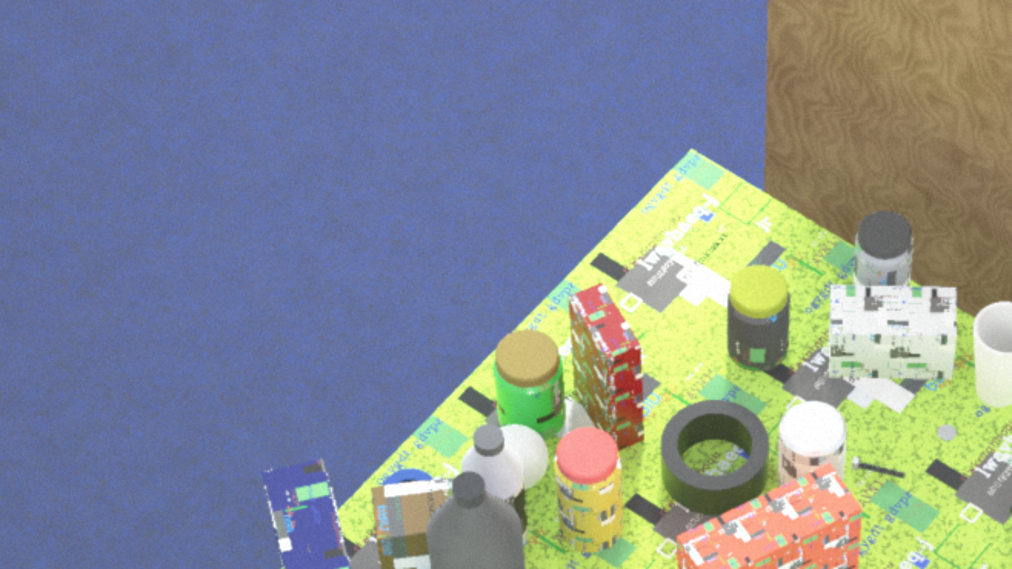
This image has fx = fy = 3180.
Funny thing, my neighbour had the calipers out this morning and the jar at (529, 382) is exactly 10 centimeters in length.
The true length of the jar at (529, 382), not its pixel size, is 10 centimeters.
